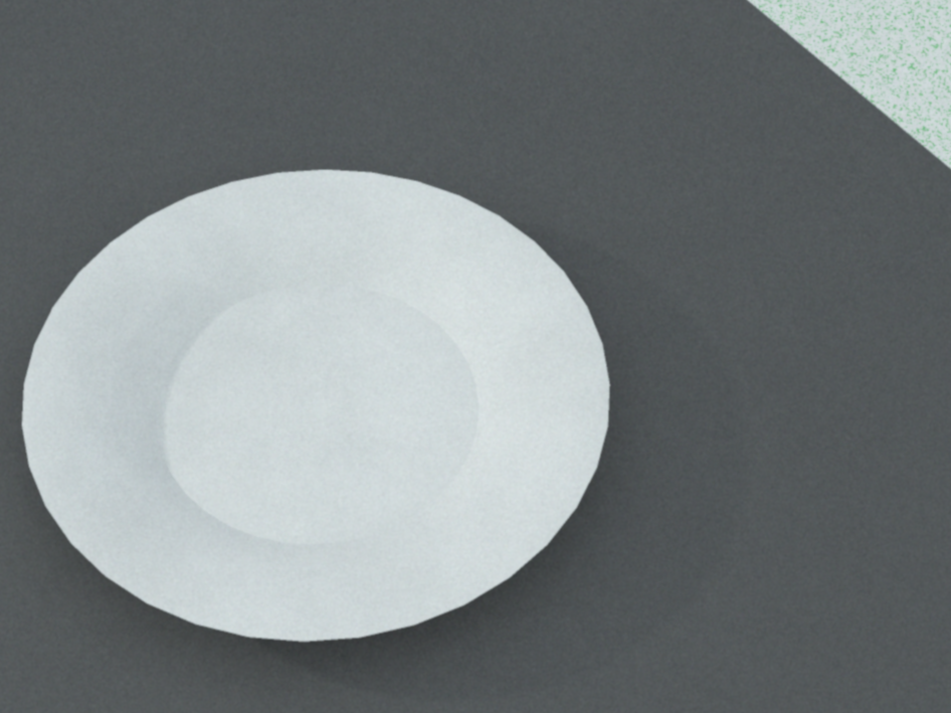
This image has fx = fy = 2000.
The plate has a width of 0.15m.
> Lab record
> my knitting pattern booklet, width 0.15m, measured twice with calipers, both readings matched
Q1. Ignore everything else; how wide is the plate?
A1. 0.15m

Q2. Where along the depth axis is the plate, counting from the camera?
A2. 0.52m

